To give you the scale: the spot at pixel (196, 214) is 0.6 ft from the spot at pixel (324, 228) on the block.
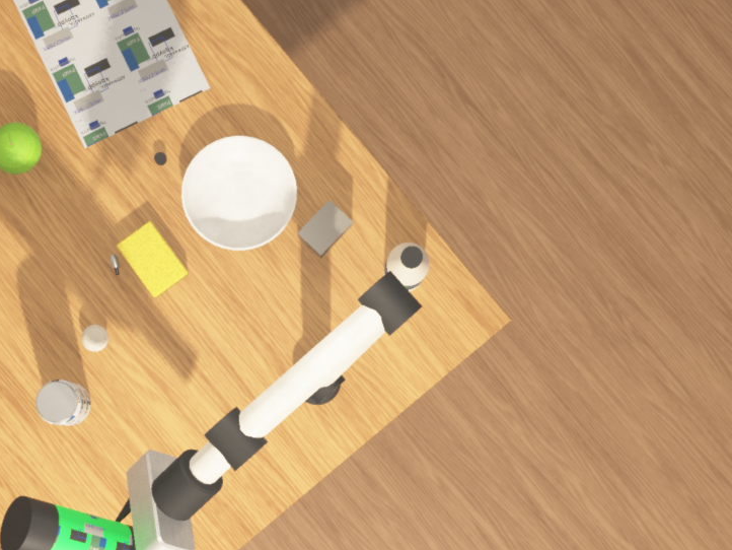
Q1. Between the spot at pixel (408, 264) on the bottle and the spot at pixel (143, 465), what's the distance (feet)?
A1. 1.4 ft

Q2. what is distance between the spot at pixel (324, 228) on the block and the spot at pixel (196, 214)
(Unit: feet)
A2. 0.6 ft

